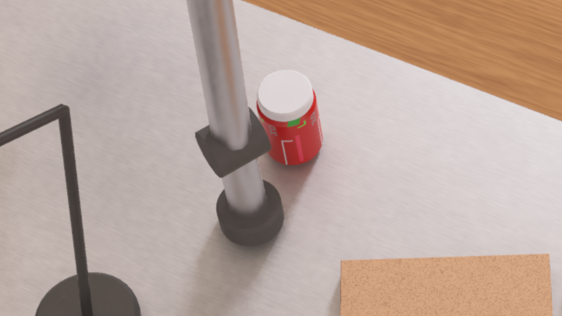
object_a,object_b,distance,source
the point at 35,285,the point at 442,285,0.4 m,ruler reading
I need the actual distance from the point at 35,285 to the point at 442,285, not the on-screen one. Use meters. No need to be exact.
0.4 m
